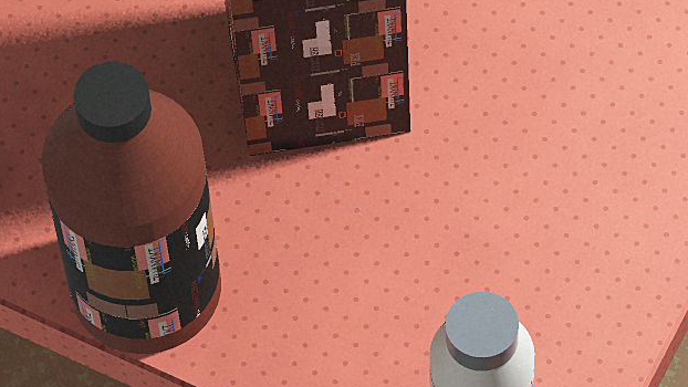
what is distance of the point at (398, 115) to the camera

1.59 metres

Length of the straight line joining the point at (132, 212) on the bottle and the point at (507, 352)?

0.16 metres

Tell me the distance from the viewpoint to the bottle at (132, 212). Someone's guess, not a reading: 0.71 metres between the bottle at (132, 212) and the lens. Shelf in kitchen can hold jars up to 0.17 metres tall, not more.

1.45 metres

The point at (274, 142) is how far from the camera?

1.6 metres

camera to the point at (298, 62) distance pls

1.54 metres

